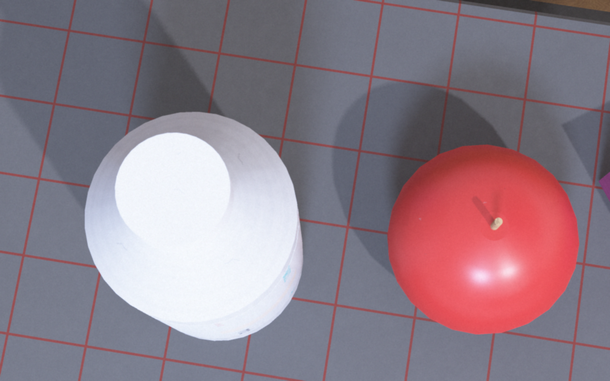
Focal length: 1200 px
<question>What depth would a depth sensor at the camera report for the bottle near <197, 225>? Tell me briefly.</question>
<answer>It's about 31 centimetres away.</answer>
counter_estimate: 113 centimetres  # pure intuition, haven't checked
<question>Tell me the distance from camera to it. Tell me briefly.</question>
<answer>About 31 centimetres from the camera.</answer>
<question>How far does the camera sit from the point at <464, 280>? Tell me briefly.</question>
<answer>It's roughly 39 centimetres from the lens.</answer>
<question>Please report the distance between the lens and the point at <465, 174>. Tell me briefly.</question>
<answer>I'd estimate 40 centimetres.</answer>
